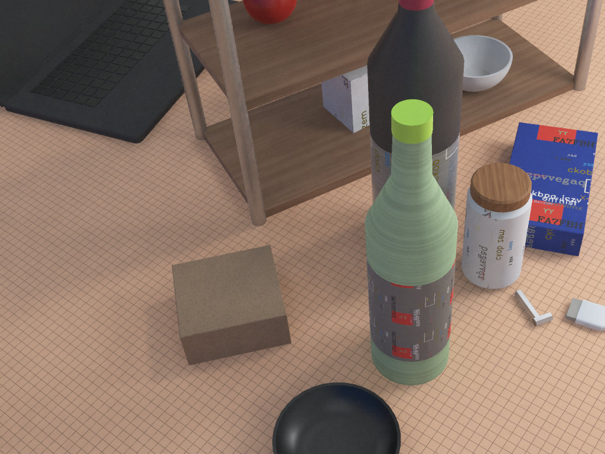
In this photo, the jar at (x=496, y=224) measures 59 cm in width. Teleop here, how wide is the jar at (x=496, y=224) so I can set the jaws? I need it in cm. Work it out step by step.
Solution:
59 cm can't be right, so I'll go by the picture.
Distance ~ 79.1 cm
Edge pixels: (465, 223), (527, 228)
Apparent size = sqrt((527 - 465)**2 + (228 - 223)**2) = 62 px
Focal length ~ 810 px
Physical size = distance * apparent size / focal length = 79.1 * 62 / 810 = 6.1 cm
